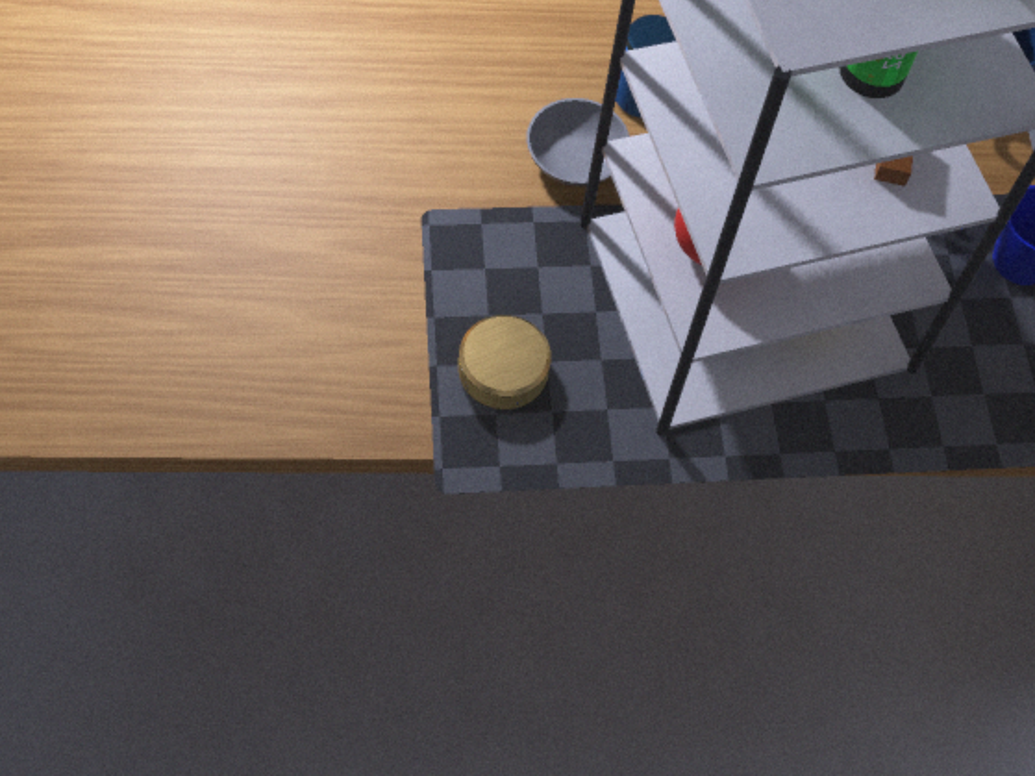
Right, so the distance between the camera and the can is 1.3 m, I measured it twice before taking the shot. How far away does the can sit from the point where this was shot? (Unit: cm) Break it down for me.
Distance = 130.0 cm (as stated)
There's nothing to calculate: the depth is 130.0 cm.
